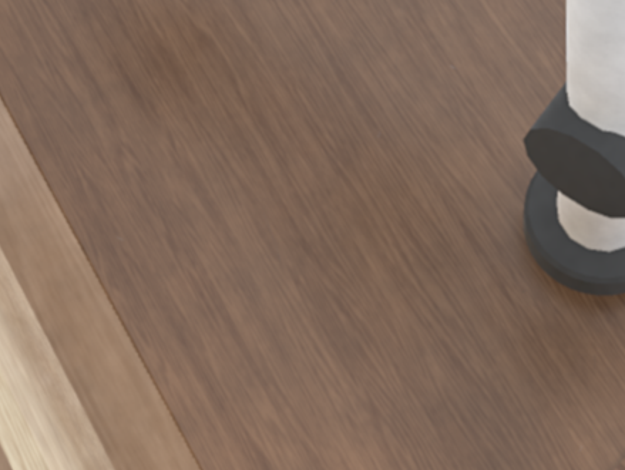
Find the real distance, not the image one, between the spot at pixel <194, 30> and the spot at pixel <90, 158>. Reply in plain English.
It comes to 0.5 ft.

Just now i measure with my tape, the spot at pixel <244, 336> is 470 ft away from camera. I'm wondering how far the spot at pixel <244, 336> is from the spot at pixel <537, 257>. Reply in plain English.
Estimated: 0.9 ft.

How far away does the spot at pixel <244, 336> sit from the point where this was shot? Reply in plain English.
It looks closer to 4.9 ft, so I'd double-check that 470 ft.

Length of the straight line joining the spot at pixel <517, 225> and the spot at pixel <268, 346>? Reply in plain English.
I get 0.8 ft.

